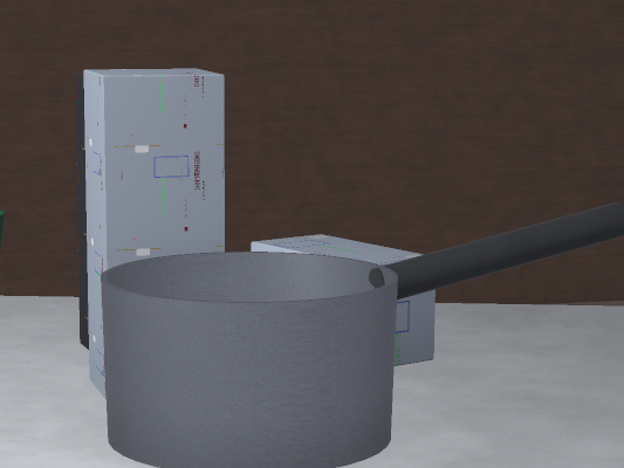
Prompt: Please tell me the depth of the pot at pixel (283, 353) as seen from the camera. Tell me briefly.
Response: The pot at pixel (283, 353) sits 89.2 centimetres from the camera.

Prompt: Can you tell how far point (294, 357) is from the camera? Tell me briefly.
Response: Point (294, 357) has a depth from the camera of 89.5 centimetres.

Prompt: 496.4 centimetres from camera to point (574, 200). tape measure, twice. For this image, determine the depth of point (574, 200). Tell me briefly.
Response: Point (574, 200) sits 496.4 centimetres from the camera.

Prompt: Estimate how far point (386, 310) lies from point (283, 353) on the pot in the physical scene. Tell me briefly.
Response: The 3D distance between point (283, 353) on the pot and point (386, 310) comes to 7.7 centimetres.

